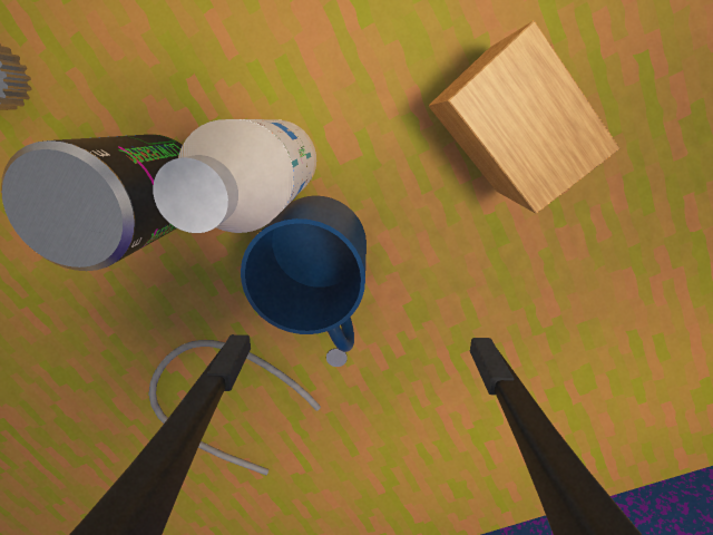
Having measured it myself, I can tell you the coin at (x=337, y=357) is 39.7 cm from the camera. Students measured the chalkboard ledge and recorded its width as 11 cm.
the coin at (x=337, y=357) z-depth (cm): 39.7
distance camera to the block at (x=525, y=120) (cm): 23.2
